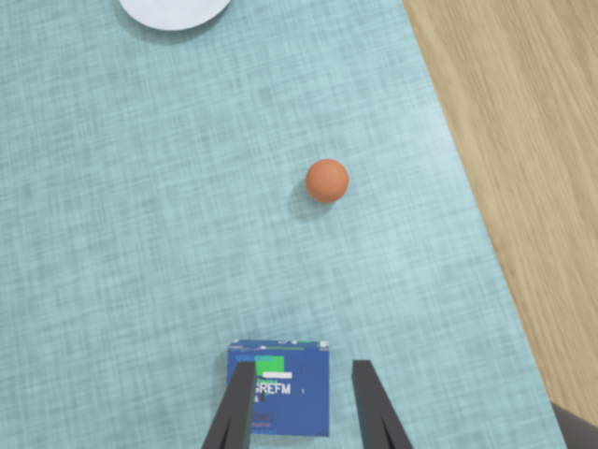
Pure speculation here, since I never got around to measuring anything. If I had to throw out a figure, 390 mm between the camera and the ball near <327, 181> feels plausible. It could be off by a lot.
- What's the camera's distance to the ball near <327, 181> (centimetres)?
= 29.7
